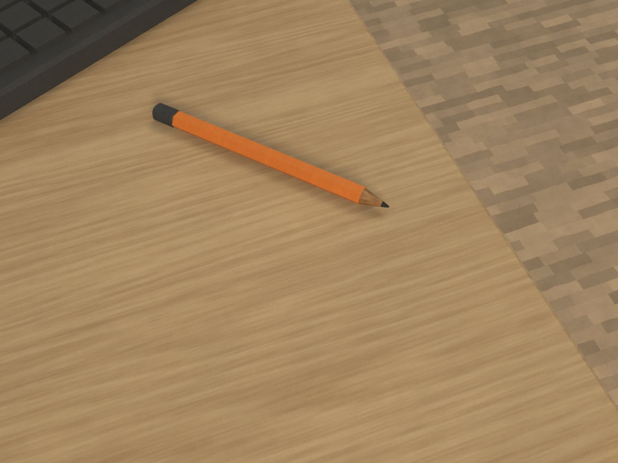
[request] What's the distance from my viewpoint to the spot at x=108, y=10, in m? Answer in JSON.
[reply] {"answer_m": 0.362}
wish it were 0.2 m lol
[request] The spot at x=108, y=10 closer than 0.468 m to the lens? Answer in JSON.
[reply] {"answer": true}
